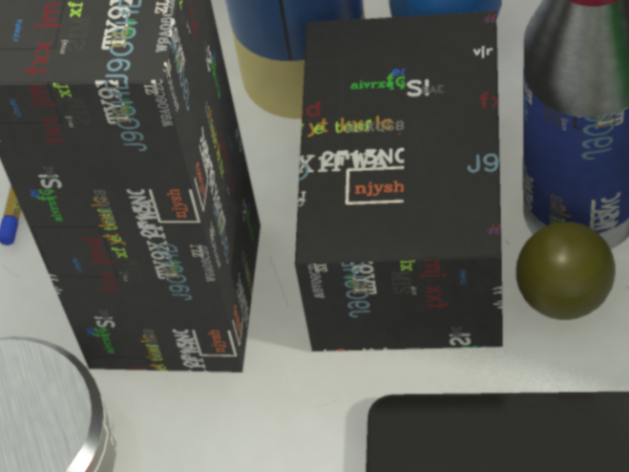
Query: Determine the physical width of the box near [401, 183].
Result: 7.9 centimeters or so.
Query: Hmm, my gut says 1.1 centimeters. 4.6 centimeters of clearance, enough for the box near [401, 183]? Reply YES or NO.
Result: NO.
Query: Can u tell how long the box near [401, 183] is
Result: Roughly 13.8 centimeters.
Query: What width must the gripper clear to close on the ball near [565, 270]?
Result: About 3.9 centimeters.
